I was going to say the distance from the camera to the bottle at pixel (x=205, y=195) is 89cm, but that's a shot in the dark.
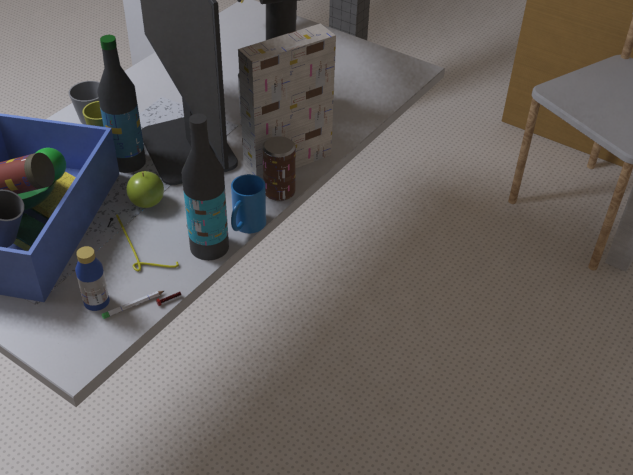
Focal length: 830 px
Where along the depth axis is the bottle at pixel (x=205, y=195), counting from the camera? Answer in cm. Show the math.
Real span ≈ 7.3 cm
Opposite edges: (183, 188), (224, 185)
Apparent span = √((224 − 183)² + (188 − 185)²) = 41 px
Distance = focal length × real span ÷ apparent span = 830 × 7.3 ÷ 41 = 147.8 cm
